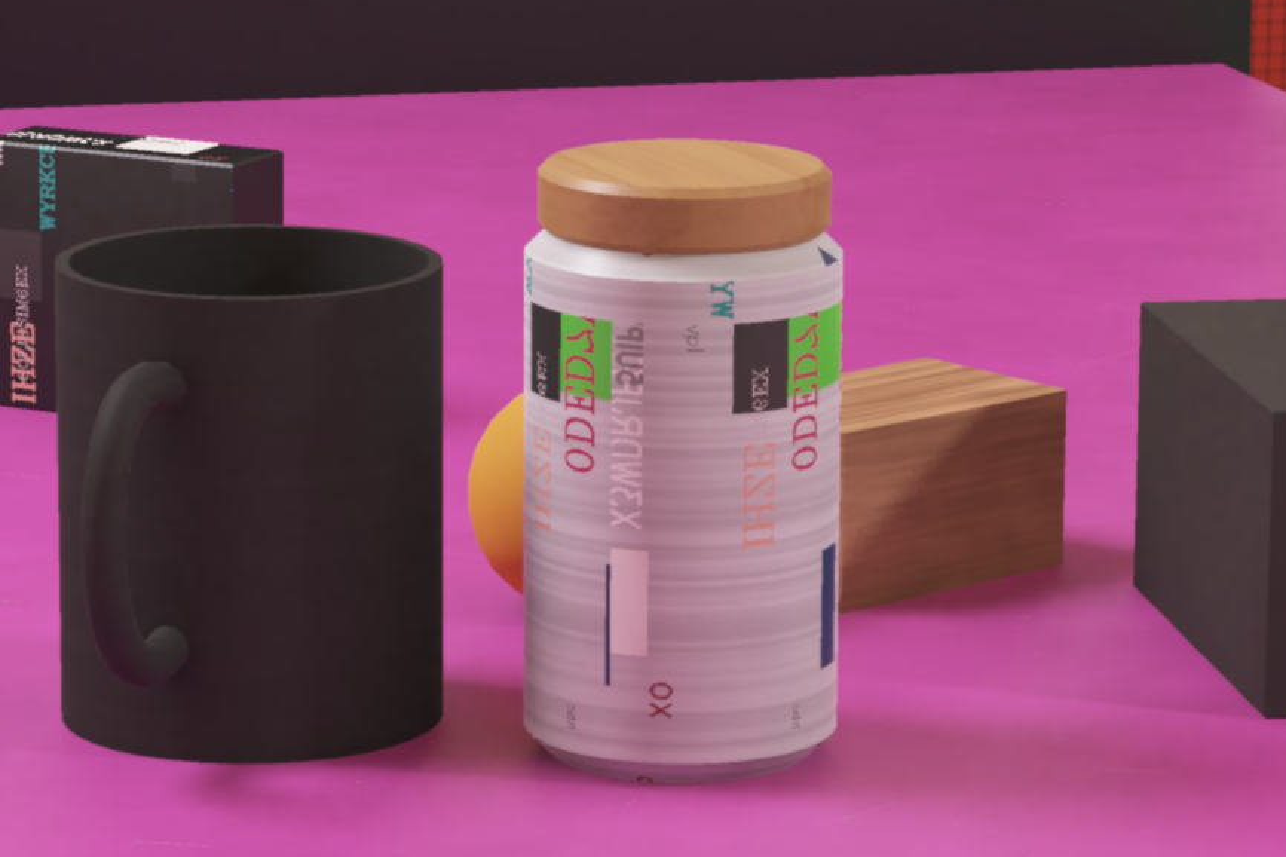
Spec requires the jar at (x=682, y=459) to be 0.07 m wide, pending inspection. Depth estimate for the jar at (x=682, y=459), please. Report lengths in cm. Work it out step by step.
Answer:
True size ≈ 7.1 cm
Edge pixels: (525, 460), (840, 461)
Apparent size = √((840 - 525)² + (461 - 460)²) = 315 px
Focal length ≈ 6220 px
Depth = focal length × true size / apparent size = 6220 × 7.1 / 315 = 140.2 cm
